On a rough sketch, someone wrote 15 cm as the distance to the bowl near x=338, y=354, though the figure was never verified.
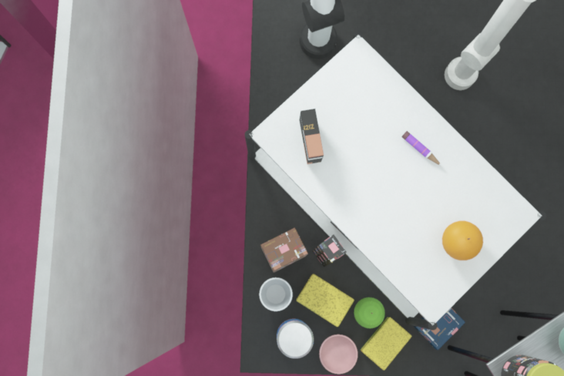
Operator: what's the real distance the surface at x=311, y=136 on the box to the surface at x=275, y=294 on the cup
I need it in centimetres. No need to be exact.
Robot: 40 cm
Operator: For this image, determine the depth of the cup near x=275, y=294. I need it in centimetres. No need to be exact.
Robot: 141 cm
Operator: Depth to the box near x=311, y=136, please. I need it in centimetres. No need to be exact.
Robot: 119 cm
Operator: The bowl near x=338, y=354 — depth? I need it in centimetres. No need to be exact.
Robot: 139 cm
